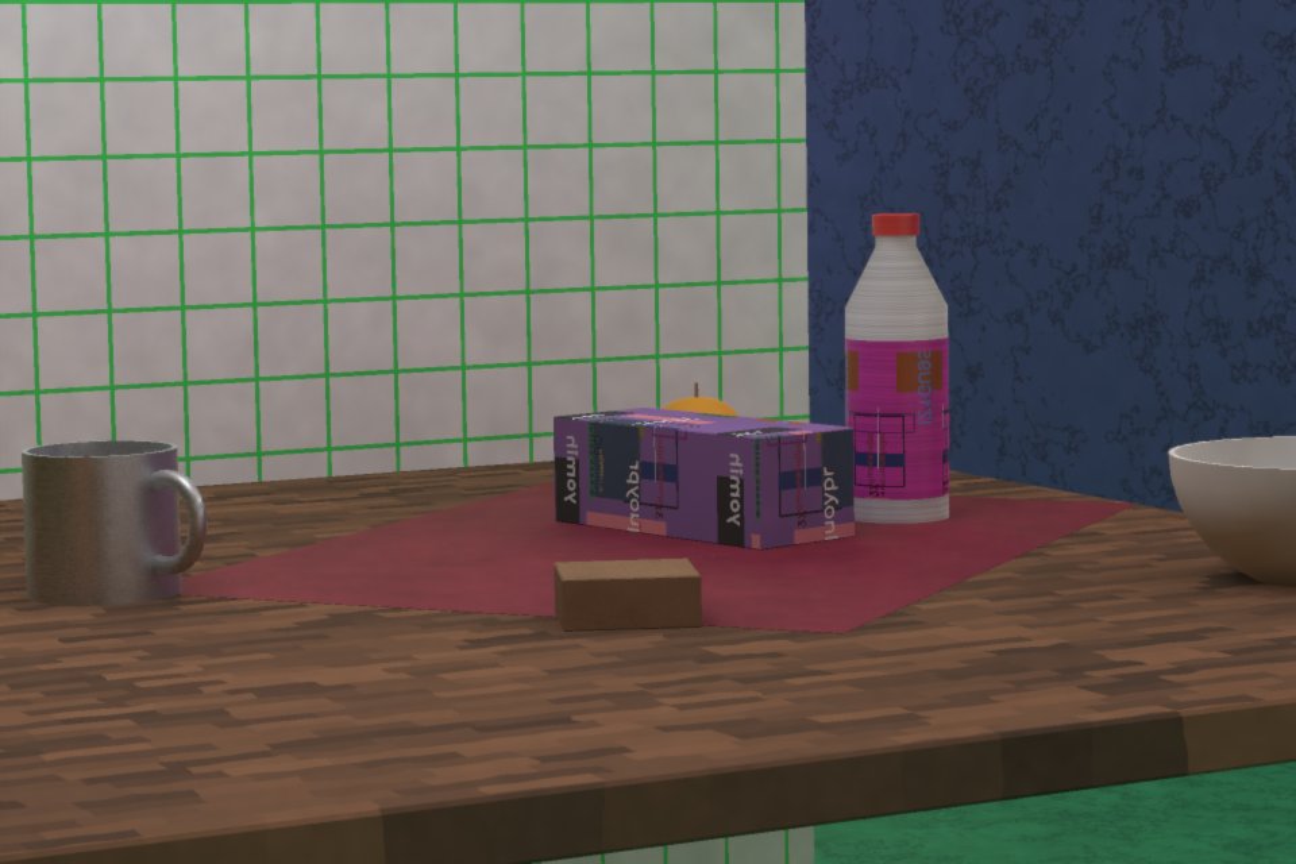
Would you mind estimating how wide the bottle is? Approximately 0.07 m.
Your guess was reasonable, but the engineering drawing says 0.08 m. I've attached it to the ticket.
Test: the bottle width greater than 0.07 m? Yes.
